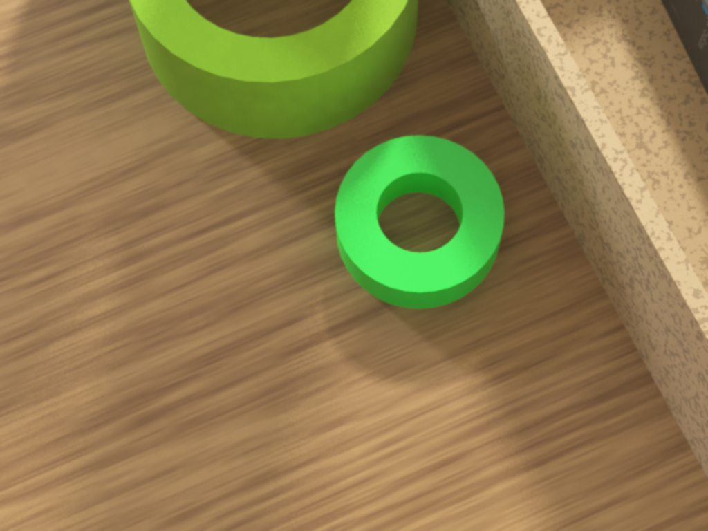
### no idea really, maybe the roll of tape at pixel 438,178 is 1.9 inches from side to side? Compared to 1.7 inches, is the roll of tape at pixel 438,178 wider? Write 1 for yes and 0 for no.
1

